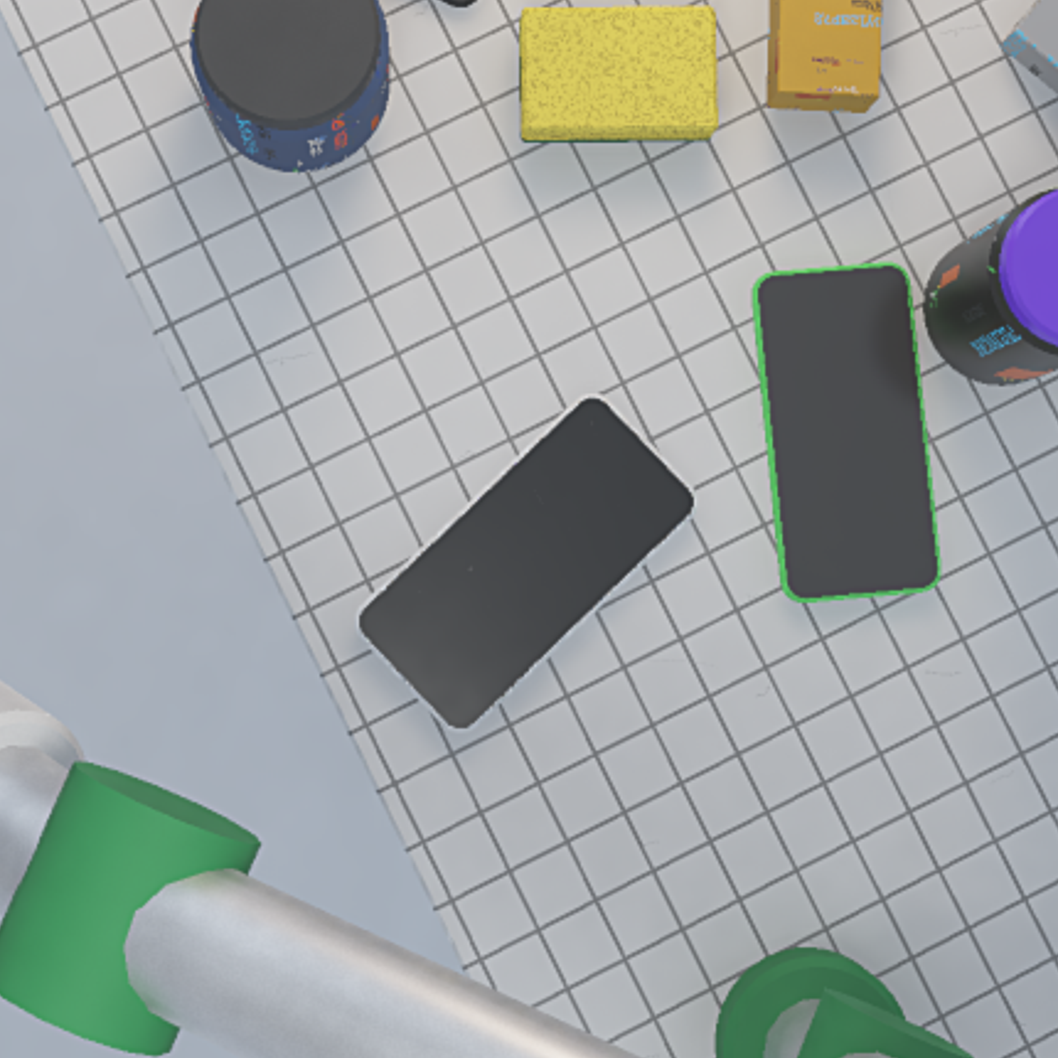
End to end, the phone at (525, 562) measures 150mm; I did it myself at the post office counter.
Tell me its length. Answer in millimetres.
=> 150
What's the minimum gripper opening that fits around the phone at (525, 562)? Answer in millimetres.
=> 72
